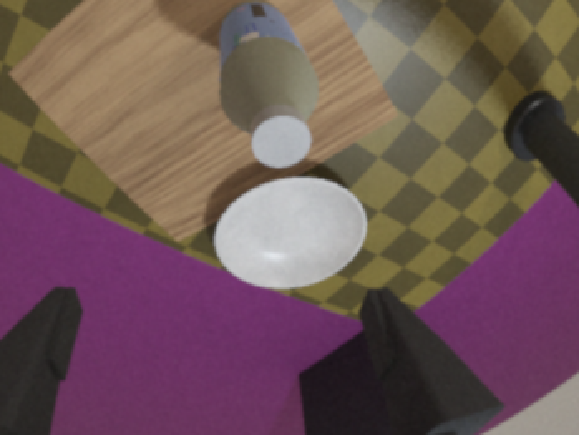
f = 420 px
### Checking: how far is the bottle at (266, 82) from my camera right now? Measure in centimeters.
Approx. 21.9 centimetres.

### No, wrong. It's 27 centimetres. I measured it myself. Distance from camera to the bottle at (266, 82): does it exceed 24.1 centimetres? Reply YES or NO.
YES.

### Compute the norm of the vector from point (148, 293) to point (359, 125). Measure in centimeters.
Approx. 169.9 centimetres.

